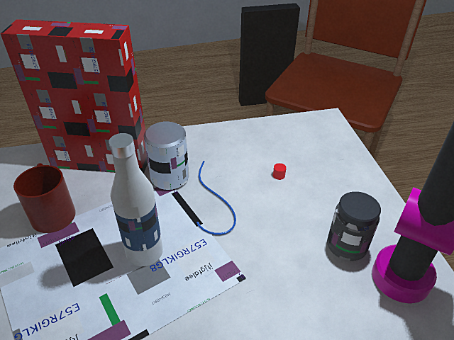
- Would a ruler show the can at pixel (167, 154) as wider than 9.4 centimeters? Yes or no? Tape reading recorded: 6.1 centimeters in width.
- no
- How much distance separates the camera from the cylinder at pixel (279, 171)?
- The z-distance from the camera to the cylinder at pixel (279, 171) is 68.9 centimeters.
